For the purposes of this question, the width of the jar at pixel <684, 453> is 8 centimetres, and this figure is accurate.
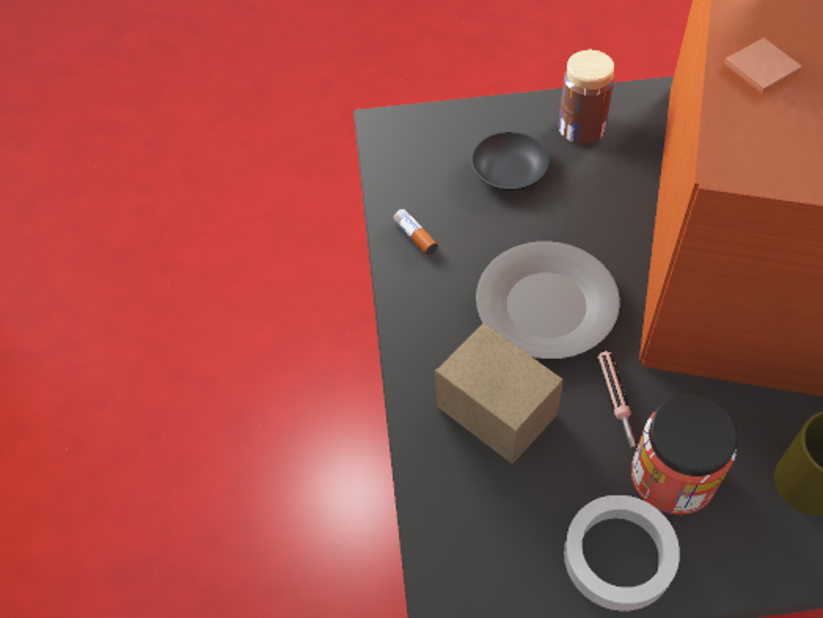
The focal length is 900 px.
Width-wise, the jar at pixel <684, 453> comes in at 8 centimetres.
